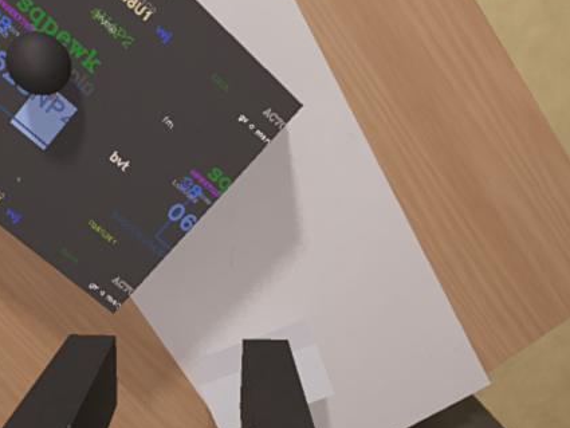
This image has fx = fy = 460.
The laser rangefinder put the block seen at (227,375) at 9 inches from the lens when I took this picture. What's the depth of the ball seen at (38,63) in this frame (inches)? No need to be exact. about 6 inches
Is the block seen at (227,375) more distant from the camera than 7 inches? yep
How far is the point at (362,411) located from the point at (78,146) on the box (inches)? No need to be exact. about 9 inches
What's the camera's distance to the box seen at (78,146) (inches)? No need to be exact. about 7 inches
